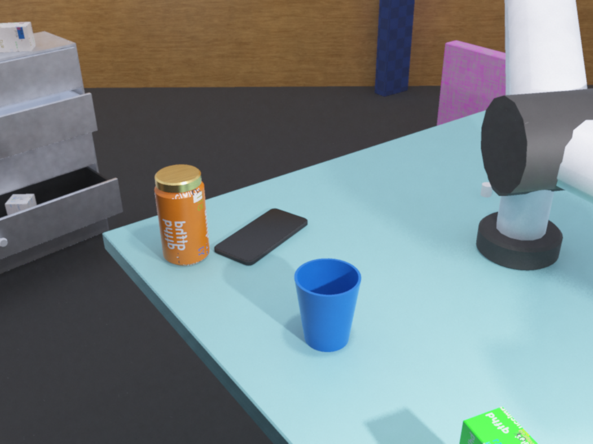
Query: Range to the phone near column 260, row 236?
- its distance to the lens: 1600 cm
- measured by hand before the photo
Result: Roughly 92.5 cm. The 1600 cm figure must have the wrong number or unit.
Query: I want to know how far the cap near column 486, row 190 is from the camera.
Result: 103.4 cm
